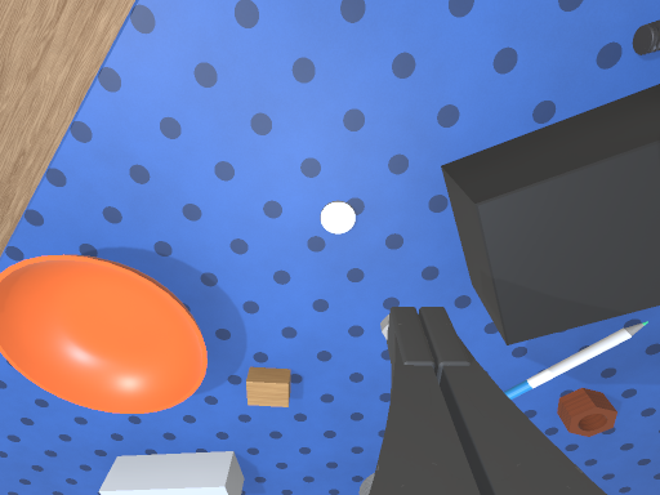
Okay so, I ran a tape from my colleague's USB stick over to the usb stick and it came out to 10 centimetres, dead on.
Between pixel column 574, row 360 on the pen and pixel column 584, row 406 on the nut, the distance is 4.3 centimetres.
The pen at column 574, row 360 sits 25 centimetres from the camera.
